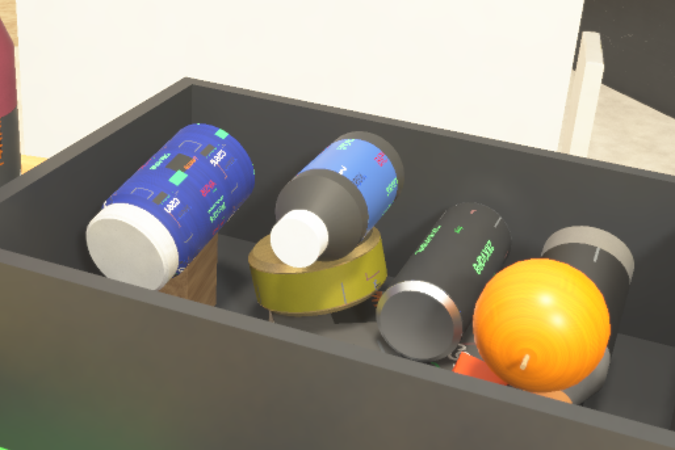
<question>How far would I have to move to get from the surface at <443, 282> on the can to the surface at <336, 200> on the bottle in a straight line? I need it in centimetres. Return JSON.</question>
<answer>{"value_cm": 8}</answer>
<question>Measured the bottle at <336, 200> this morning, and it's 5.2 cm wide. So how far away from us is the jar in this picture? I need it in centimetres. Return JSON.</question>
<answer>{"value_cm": 65.6}</answer>
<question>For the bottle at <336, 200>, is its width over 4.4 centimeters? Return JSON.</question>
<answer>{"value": true}</answer>
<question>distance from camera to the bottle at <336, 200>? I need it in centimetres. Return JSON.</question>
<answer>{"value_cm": 64.1}</answer>
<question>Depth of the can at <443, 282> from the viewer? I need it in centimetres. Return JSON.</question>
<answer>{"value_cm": 65.5}</answer>
